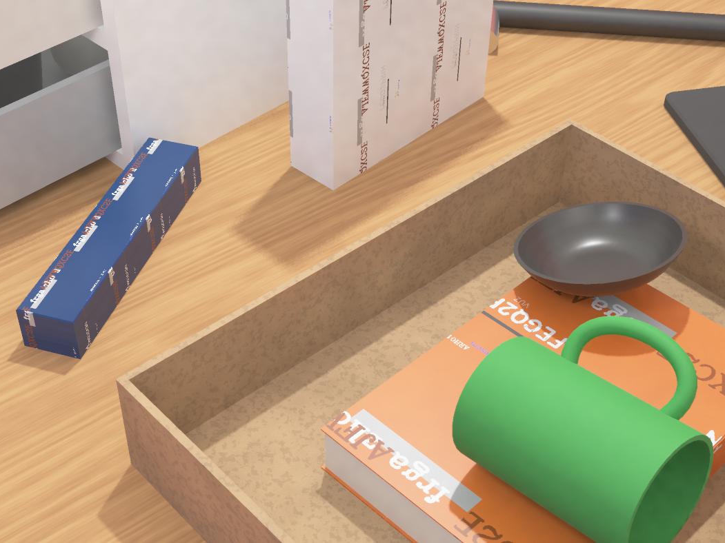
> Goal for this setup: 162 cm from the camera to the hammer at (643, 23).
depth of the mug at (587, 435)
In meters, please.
0.577m
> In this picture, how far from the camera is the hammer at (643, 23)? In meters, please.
1.086m
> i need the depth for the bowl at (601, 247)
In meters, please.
0.799m
